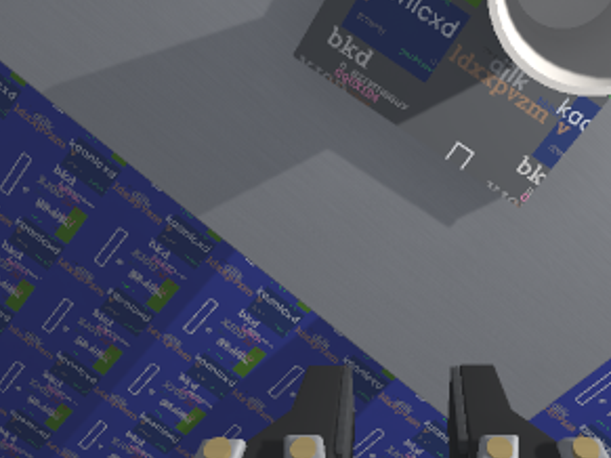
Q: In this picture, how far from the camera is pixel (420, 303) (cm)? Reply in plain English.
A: I'd say 37.6 centimetres.
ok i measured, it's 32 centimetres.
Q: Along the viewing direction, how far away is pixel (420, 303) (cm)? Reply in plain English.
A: It's 32 centimetres away.
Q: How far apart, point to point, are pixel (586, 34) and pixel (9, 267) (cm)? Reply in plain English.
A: 111.4 centimetres
